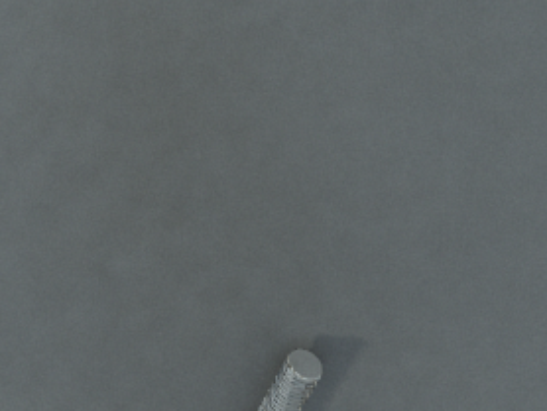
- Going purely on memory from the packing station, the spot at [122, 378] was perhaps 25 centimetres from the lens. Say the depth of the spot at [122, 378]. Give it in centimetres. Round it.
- The depth is 13 centimetres.
